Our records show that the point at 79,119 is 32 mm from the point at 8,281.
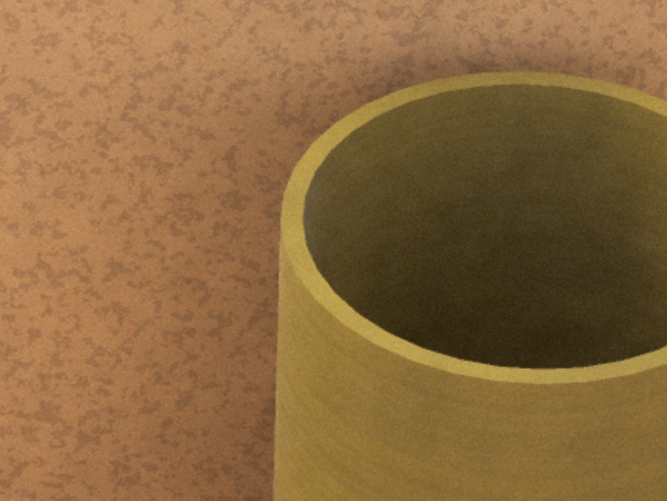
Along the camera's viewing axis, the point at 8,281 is 857 mm out.
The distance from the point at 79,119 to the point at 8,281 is 32 mm.
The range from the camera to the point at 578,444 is 786 mm.
